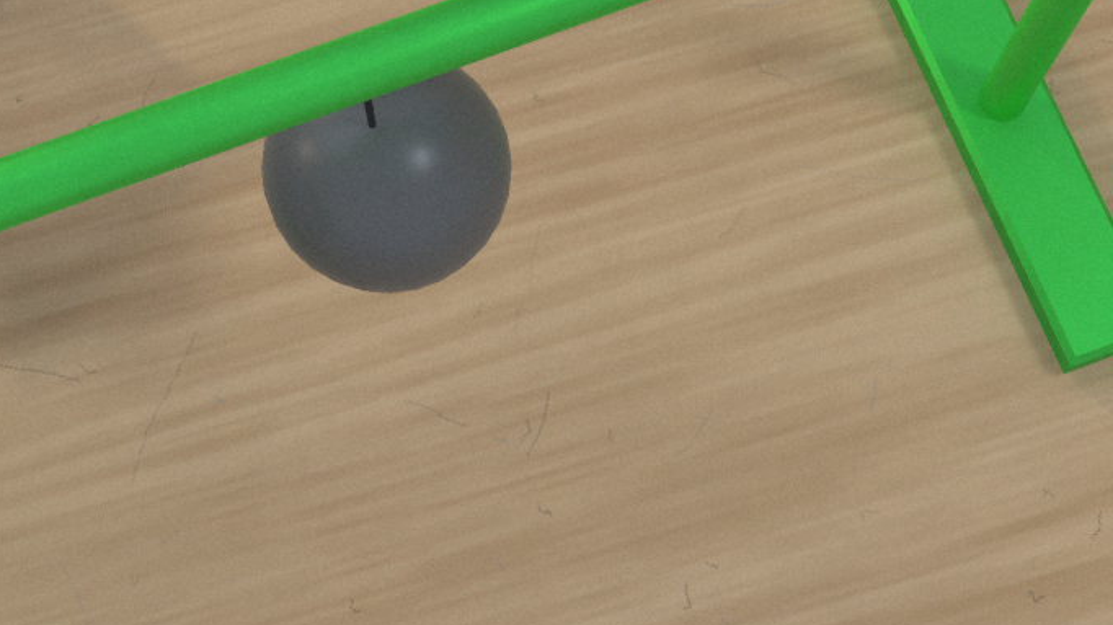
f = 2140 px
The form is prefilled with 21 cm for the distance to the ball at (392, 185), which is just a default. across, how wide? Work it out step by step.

Depth ≈ 47.5 cm
Edge pixels: (282, 234), (509, 153)
Size in the image = √((509 − 282)² + (234 − 153)²) = 241 px
Real size = depth × size in the image / focal length = 47.5 × 241 / 2140 = 5.3 cm
